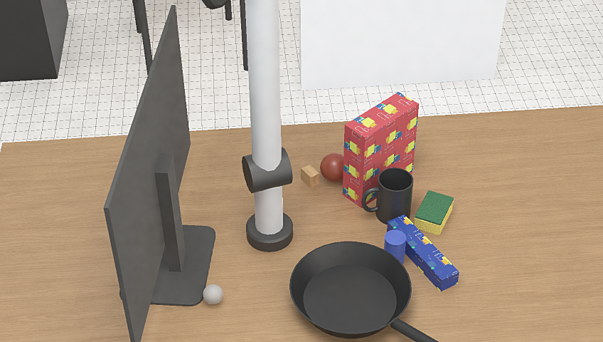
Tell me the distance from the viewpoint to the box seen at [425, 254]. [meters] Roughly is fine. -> Roughly 1.9 metres.
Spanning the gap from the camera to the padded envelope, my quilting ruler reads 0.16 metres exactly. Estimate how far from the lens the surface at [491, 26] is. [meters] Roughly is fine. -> Somewhere near 3.5 metres.
